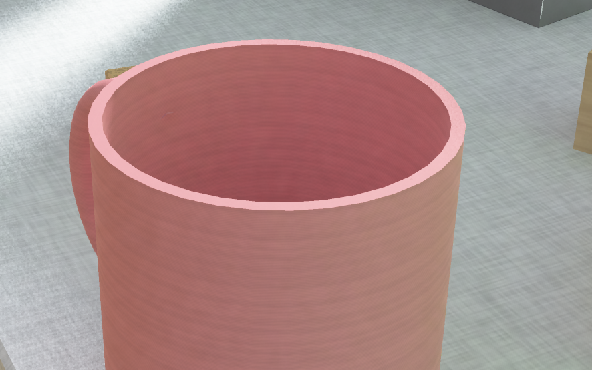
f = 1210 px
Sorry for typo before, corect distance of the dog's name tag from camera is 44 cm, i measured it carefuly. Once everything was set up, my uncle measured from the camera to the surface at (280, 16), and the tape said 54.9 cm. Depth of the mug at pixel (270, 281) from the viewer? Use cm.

23.4 cm from the camera.

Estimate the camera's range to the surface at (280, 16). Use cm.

That's given as 54.9 cm.

